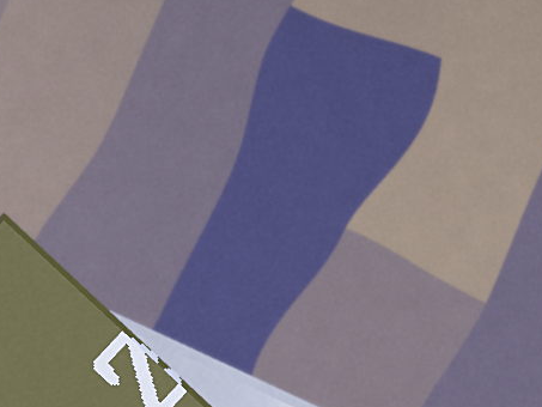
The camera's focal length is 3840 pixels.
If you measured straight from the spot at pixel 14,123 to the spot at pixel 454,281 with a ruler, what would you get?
0.174 metres
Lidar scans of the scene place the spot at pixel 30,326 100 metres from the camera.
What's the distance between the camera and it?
100 metres can't be right. It looks like about 0.491 metres.
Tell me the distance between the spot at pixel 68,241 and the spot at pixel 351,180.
0.108 metres
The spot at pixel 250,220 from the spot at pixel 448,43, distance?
0.1 metres
